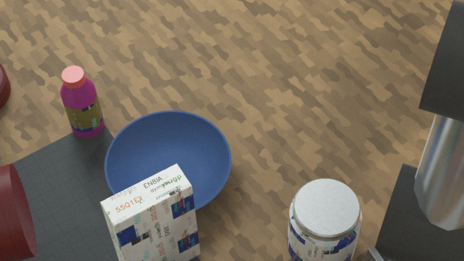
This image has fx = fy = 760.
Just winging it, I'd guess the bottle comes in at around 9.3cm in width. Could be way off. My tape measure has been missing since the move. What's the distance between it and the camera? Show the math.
Real size ≈ 4.8 cm
Edges: (64, 106), (97, 96)
Apparent size = √((97 − 64)² + (106 − 96)²) = 34 px
Depth = focal length × real size ÷ apparent size = 760 × 4.8 ÷ 34 = 107.3 cm
